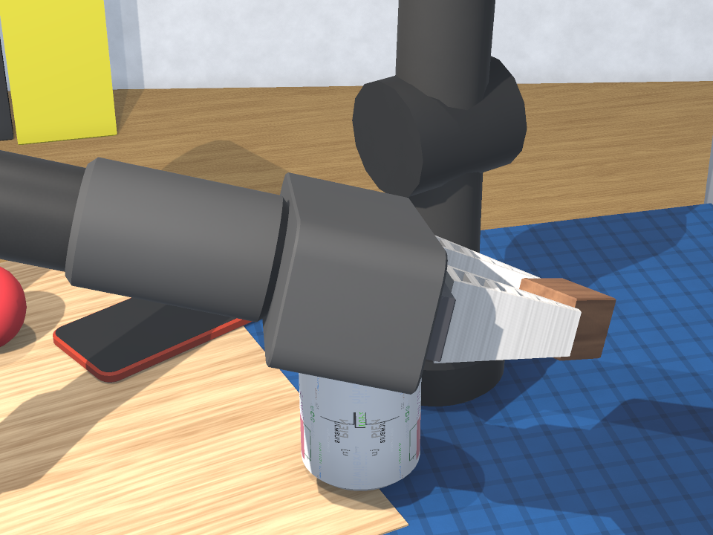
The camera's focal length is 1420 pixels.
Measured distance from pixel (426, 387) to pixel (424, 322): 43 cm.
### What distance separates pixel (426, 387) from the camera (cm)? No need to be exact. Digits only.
91

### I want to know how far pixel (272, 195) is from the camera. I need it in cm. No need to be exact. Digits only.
53

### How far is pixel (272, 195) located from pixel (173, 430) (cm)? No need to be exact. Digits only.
40

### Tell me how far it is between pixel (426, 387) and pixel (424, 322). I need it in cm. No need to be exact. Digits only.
43

